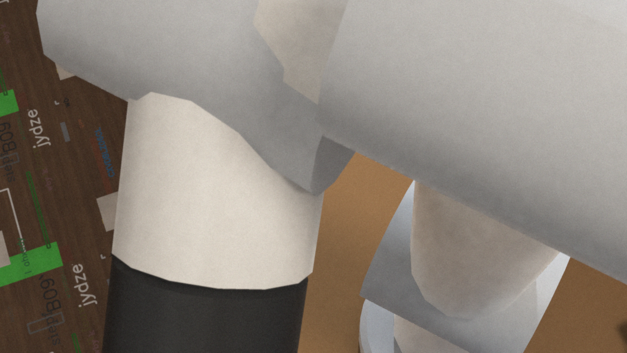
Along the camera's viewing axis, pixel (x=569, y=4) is 19.9 cm out.
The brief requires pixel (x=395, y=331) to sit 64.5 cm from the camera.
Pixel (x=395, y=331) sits 63.1 cm from the camera.
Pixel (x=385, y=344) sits 64.3 cm from the camera.
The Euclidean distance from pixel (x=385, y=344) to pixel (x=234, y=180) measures 39.5 cm.
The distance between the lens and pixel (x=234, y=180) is 26.6 cm.
